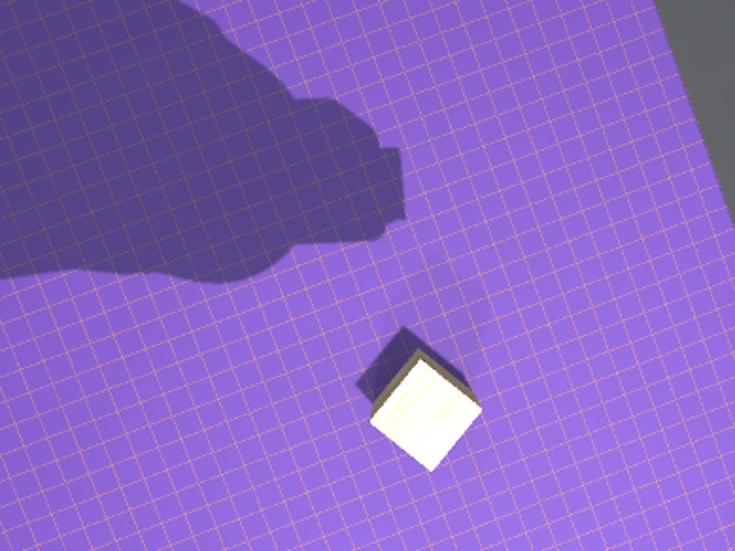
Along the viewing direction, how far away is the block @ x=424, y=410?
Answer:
Approx. 37.6 centimeters.
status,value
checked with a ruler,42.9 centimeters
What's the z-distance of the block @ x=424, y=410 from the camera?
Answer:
42.9 centimeters.
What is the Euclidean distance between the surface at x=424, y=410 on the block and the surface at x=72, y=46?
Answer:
Approx. 30.9 centimeters.
